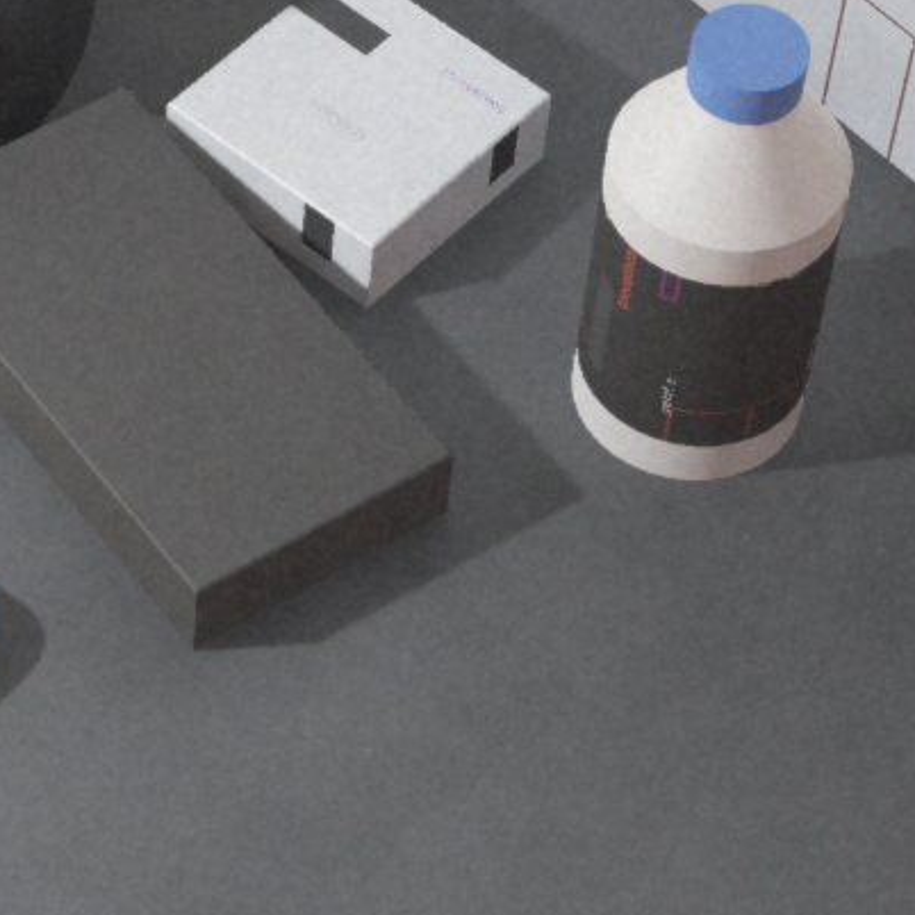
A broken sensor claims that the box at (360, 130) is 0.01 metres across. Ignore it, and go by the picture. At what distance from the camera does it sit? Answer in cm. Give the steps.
Actual span ≈ 8.2 cm
Edge pixels: (249, 221), (463, 37)
Span in pixels = √((463 − 249)² + (221 − 37)²) = 282 px
Focal length ≈ 4940 px
Depth = focal length × actual span ÷ span in pixels = 4940 × 8.2 ÷ 282 = 143.6 cm
